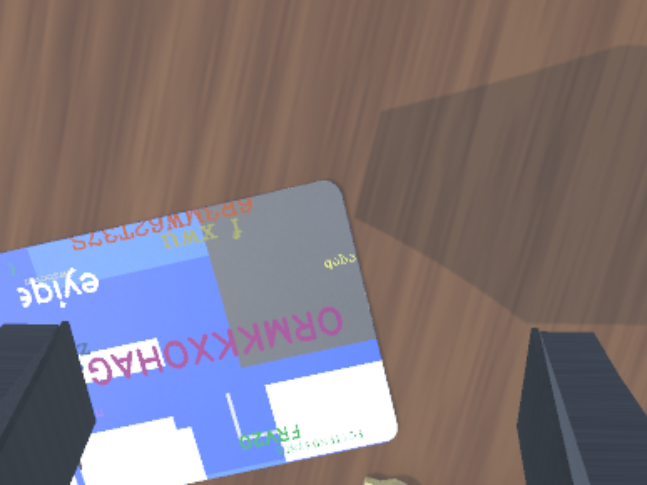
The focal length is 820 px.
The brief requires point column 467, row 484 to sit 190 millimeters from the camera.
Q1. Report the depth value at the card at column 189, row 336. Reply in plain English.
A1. Estimated at 162 millimeters.

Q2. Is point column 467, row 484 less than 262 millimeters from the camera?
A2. yep

